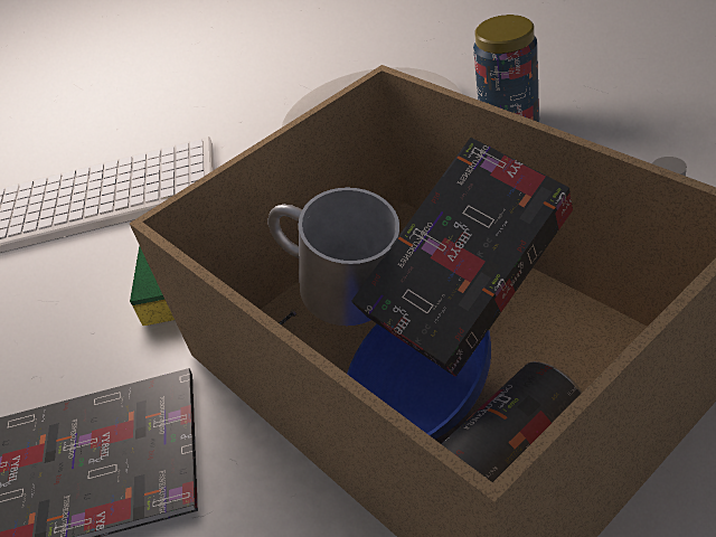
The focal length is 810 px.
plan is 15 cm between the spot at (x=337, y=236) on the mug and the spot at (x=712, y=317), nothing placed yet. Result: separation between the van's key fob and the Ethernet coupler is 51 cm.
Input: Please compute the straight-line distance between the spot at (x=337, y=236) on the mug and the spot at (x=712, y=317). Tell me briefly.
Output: 32 cm or so.
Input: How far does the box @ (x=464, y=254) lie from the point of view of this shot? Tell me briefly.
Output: Roughly 62 cm.
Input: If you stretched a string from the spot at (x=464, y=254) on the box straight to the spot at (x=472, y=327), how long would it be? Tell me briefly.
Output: roughly 6 cm
